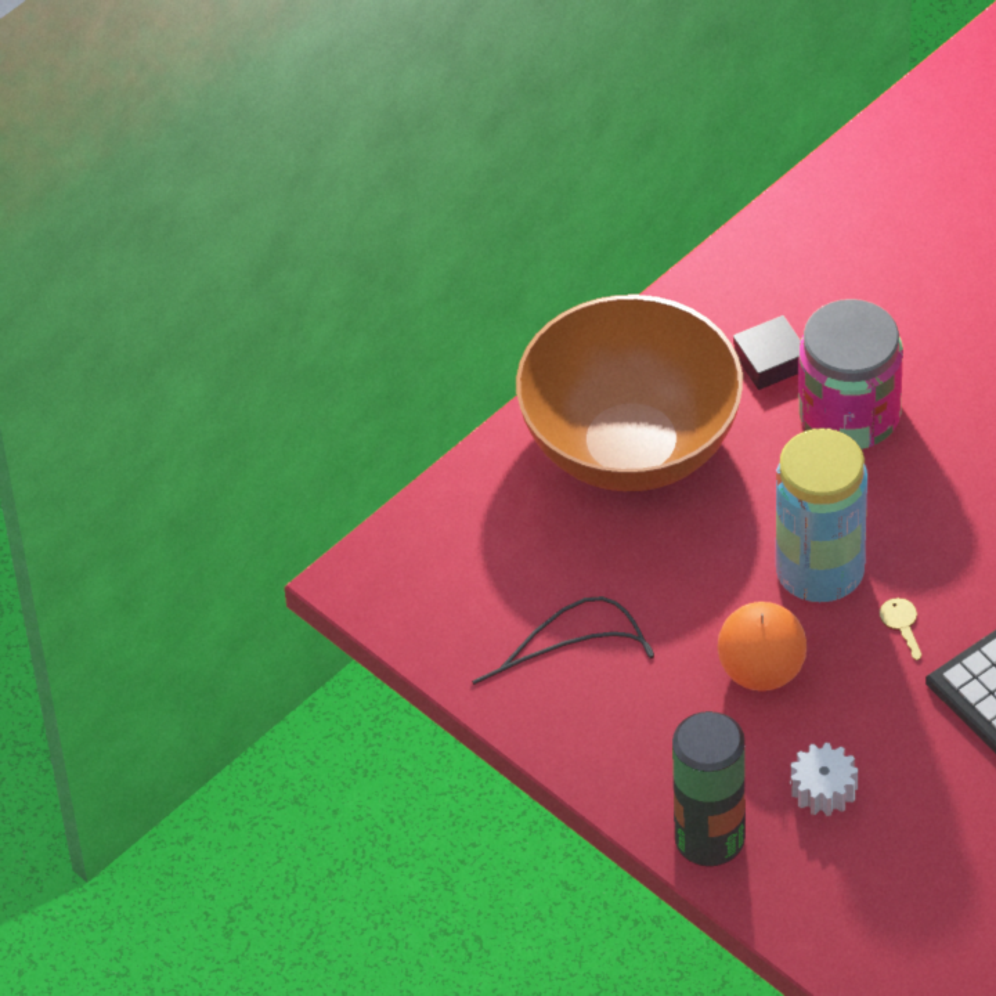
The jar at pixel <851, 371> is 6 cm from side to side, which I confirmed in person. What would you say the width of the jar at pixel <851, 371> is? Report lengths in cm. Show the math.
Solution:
True size ≈ 6.0 cm (as stated)
There's nothing to calculate: the width is 6.0 cm.
